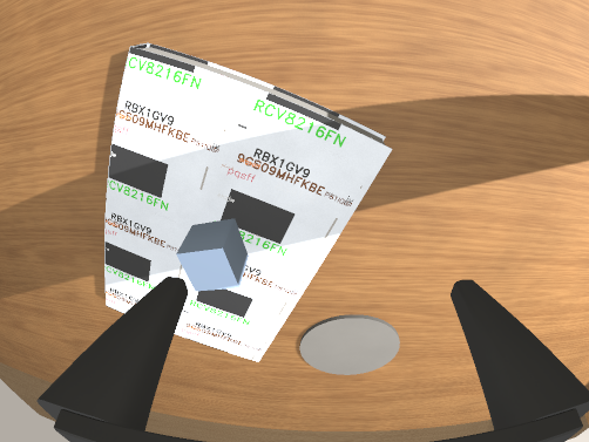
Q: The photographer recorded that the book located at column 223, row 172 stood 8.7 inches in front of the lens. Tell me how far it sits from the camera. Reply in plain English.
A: 8.7 inches, as you mentioned.
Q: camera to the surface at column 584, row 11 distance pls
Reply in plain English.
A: The camera is 5.6 inches from the surface at column 584, row 11.
